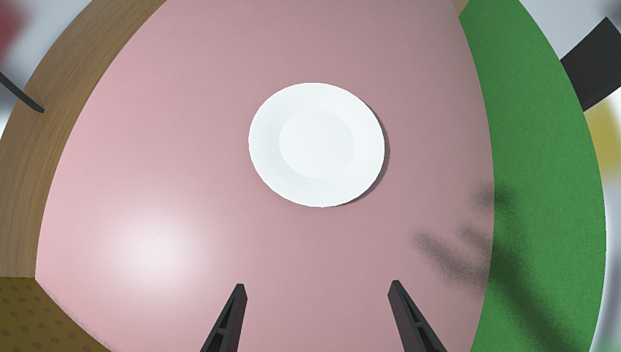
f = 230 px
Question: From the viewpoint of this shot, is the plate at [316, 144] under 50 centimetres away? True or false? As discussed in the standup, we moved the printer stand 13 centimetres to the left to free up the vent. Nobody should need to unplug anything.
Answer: true

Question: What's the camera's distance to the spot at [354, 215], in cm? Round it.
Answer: 36 centimetres

